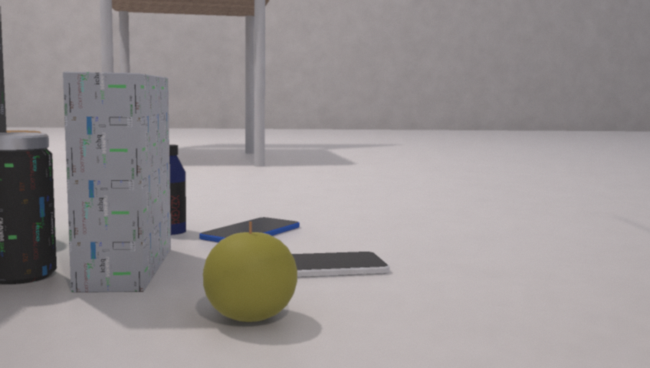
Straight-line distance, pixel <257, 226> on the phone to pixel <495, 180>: 79 cm.
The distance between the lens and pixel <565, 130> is 392 cm.
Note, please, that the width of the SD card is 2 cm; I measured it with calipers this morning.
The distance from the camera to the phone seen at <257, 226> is 92 cm.
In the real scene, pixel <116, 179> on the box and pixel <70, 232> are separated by 7 cm, point to point.
